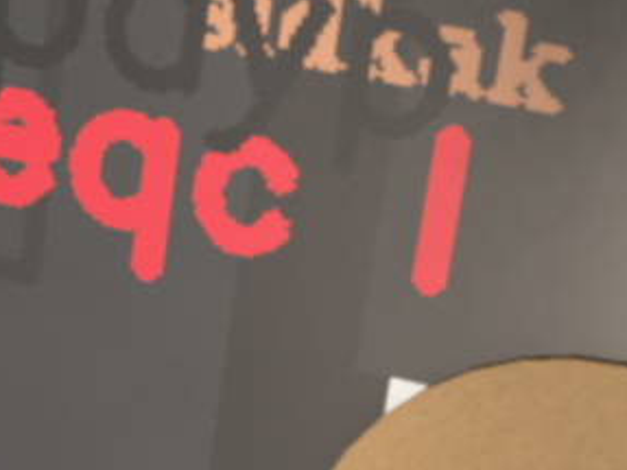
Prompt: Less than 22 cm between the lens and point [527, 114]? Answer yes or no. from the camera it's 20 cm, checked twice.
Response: Yes.

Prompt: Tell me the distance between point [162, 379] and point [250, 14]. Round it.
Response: 6 cm.

